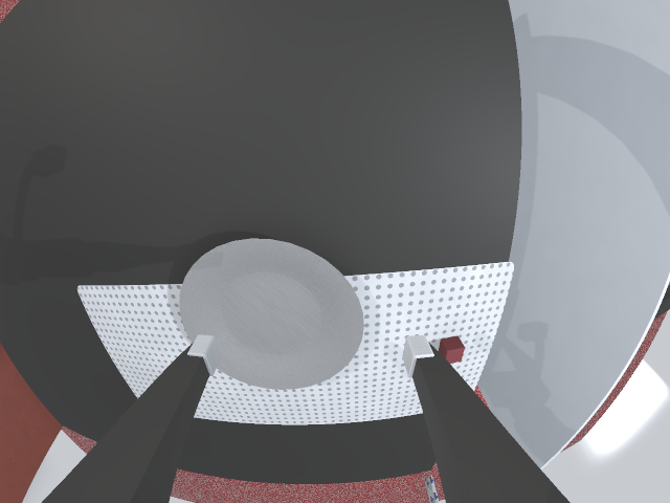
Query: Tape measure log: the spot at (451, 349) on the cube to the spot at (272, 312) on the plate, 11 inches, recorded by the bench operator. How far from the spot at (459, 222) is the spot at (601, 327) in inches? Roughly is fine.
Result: ~19 inches
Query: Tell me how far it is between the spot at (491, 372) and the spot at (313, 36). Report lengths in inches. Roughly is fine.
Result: ~45 inches
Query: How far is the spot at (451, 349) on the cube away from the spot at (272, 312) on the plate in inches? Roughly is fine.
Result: 11 inches
